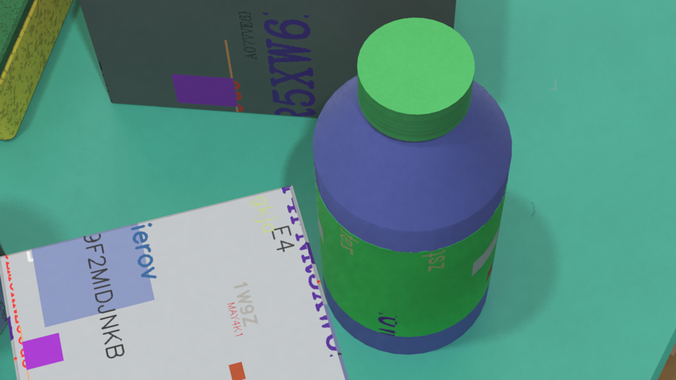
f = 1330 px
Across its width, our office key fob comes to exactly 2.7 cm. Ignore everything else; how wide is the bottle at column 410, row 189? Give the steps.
Depth ≈ 37.1 cm
Endpoints: (316, 192), (507, 180)
Apparent span = √((507 - 316)² + (192 - 180)²) = 191 px
Actual span = depth · apparent span / focal length = 37.1 · 191 / 1330 = 5.3 cm
